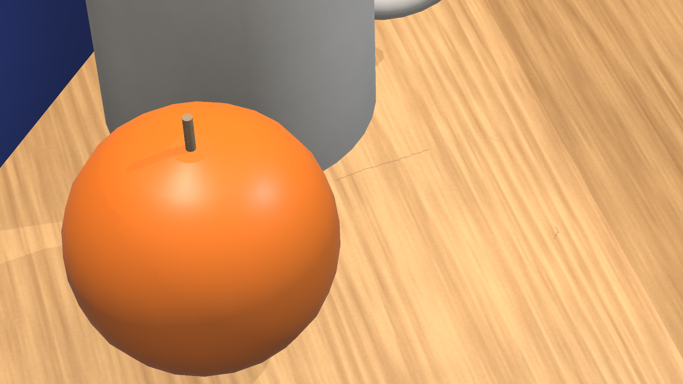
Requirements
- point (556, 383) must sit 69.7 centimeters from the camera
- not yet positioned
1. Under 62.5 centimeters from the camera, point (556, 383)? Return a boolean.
true
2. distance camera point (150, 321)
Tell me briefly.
Somewhere near 43.8 centimeters.
